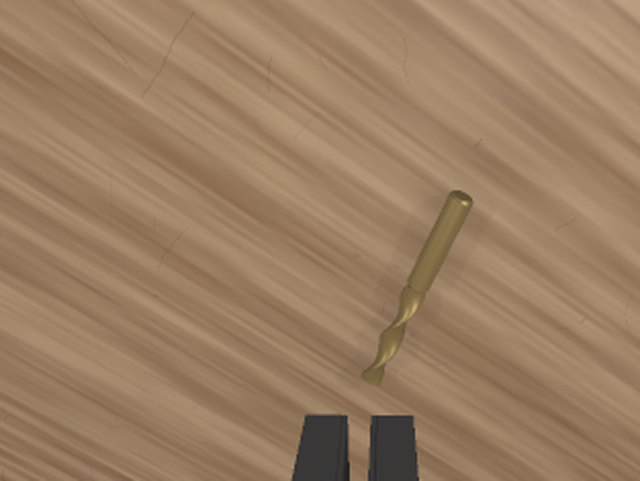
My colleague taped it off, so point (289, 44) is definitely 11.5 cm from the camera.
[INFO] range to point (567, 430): 14.9 cm
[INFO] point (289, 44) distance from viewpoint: 11.5 cm
